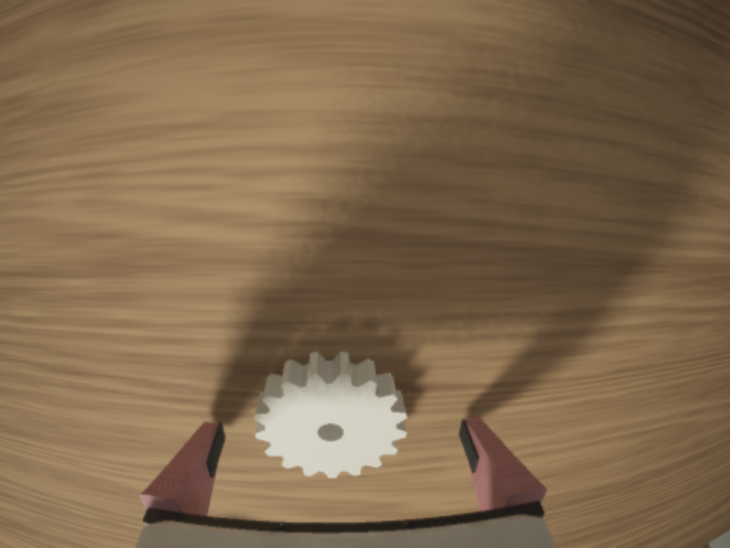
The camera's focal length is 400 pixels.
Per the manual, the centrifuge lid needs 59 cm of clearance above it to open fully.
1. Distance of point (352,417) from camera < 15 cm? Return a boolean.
True
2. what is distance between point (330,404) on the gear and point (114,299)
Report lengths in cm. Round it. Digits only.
8
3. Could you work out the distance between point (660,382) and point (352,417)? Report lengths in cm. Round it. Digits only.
15
